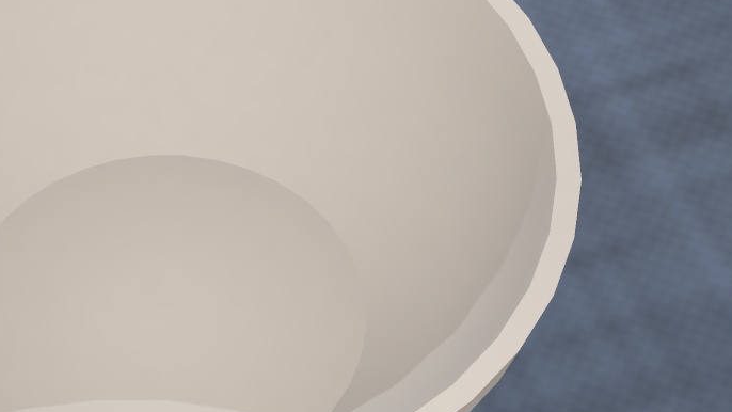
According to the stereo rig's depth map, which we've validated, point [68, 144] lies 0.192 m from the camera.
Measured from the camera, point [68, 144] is 0.192 m away.
